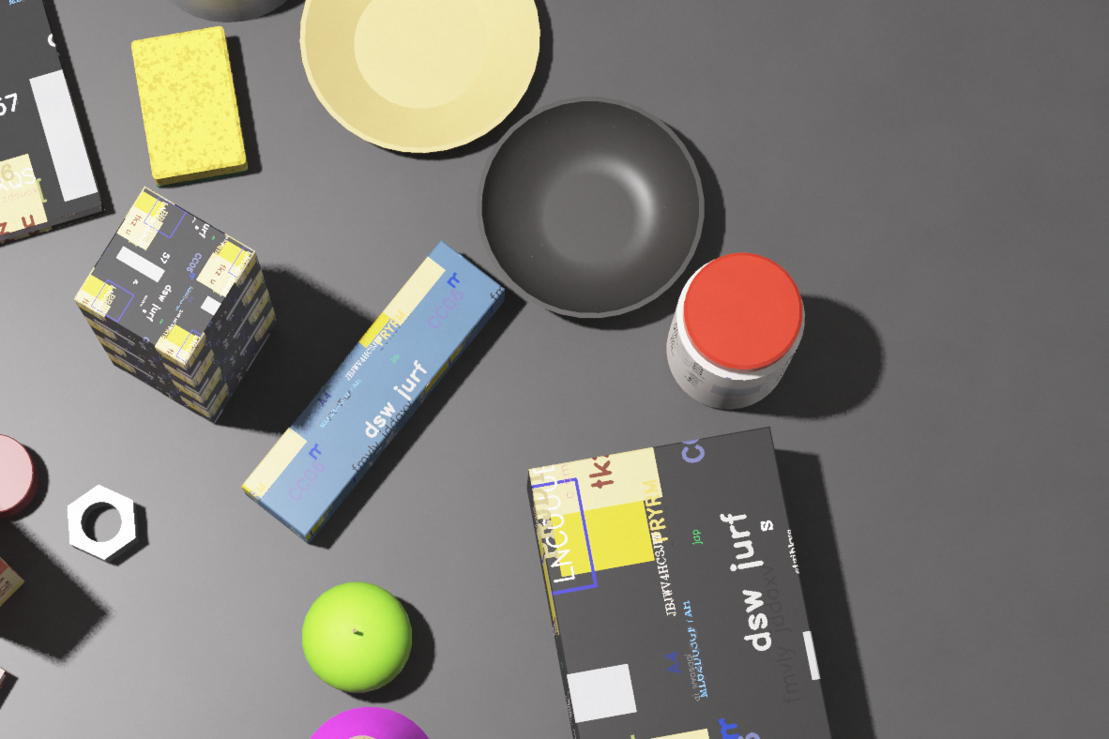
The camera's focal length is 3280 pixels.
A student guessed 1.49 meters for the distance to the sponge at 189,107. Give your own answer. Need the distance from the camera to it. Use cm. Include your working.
Real size ≈ 5.6 cm
Edge pixels: (143, 115), (235, 99)
Size in pixels = √((235 − 143)² + (115 − 99)²) = 93 px
Depth = focal length × real size / size in pixels = 3280 × 5.6 / 93 = 197.5 cm
